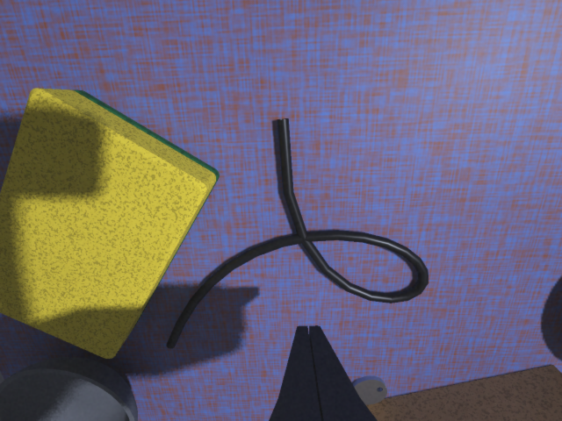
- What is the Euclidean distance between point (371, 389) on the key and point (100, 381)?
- The distance is about 16.2 centimetres.
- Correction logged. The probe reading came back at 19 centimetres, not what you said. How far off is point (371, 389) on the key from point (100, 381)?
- Straight line: 19 centimetres.
